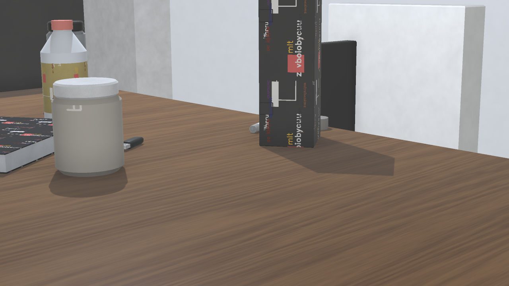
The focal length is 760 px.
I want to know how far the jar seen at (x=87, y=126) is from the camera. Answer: 0.77 meters
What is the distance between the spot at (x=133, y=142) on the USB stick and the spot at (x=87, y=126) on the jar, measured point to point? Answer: 0.15 meters
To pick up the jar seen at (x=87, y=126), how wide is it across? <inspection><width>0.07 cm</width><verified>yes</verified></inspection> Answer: Roughly 0.07 meters. The 0.07 cm figure must have the wrong number or unit.
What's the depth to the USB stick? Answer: 0.92 meters
